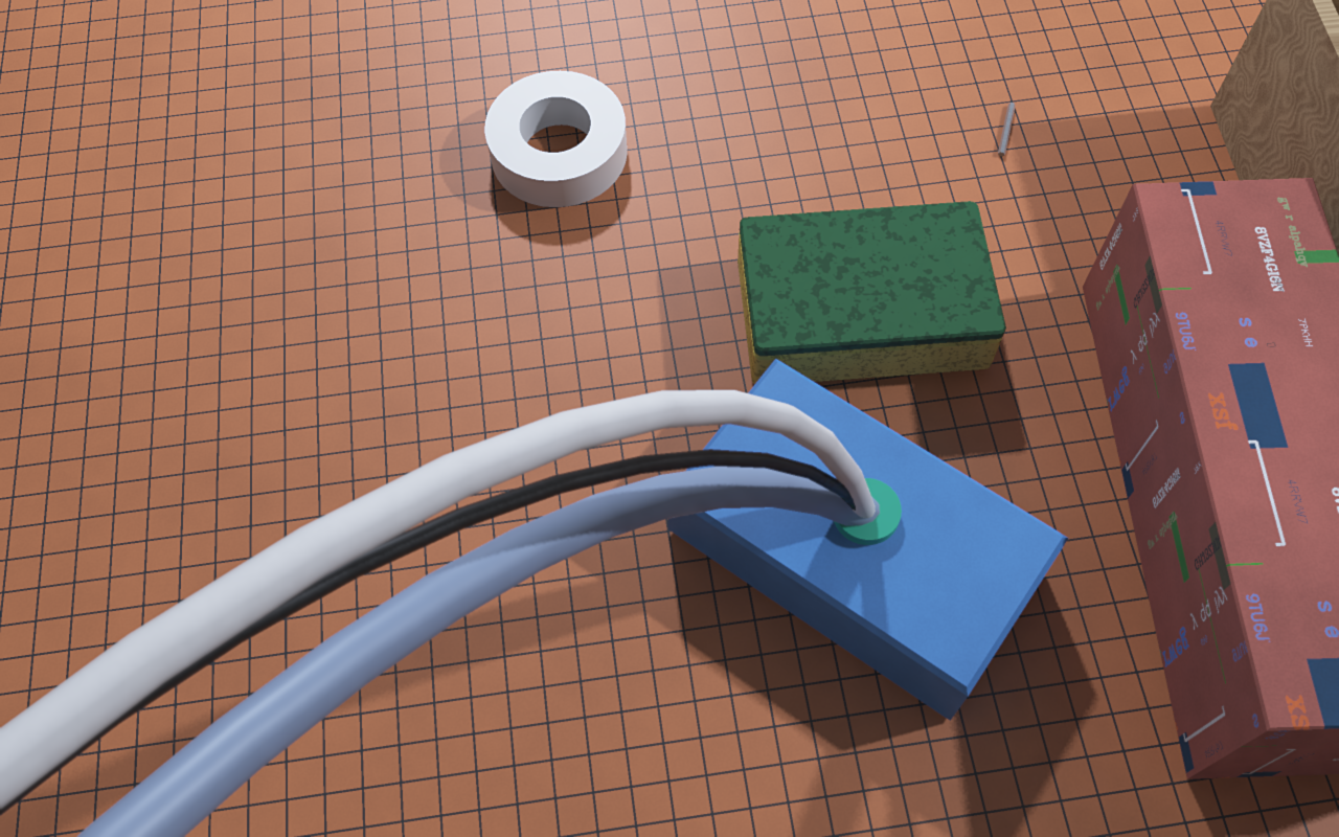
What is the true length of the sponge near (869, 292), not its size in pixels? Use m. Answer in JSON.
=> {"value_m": 0.101}
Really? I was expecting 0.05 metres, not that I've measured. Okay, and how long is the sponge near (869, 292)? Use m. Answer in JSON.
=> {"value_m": 0.101}
